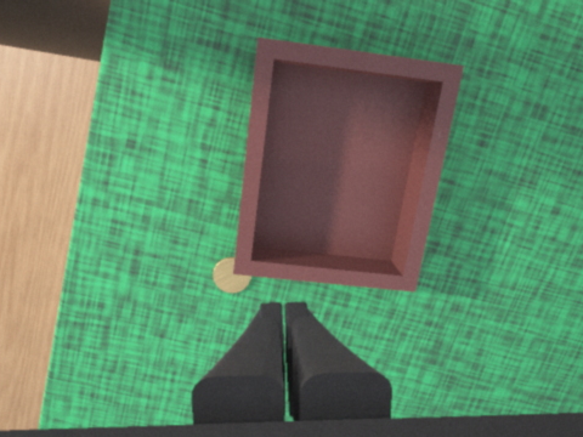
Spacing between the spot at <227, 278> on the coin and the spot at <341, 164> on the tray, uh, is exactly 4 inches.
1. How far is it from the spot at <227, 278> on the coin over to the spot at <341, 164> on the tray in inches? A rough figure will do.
4
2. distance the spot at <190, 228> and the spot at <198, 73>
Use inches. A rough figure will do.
4
